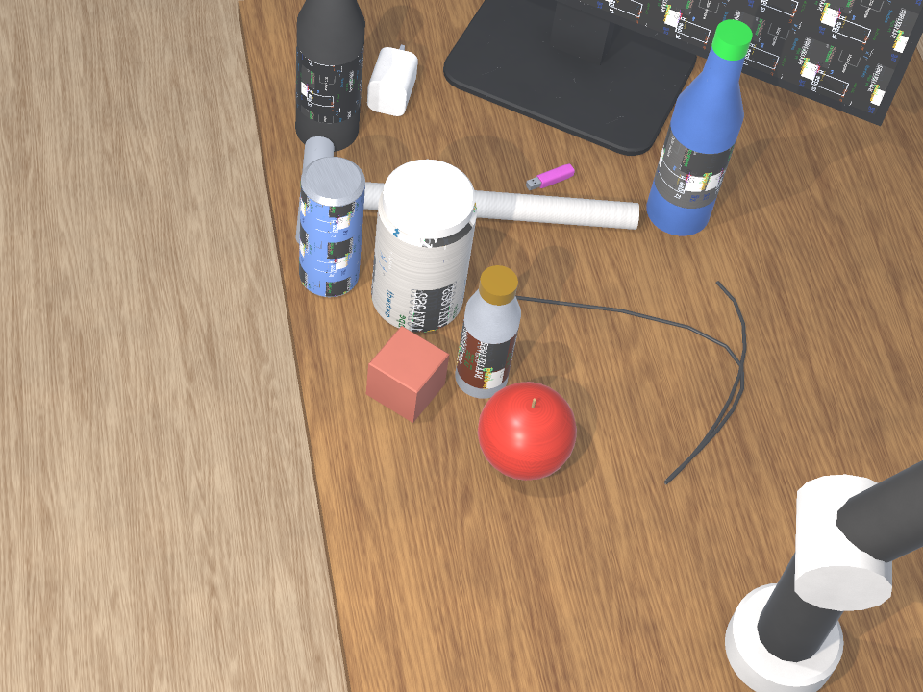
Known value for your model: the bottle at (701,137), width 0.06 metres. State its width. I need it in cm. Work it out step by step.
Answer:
True span ≈ 6.0 cm (your figure)
No estimate is needed, so the answer is 6.0 cm.
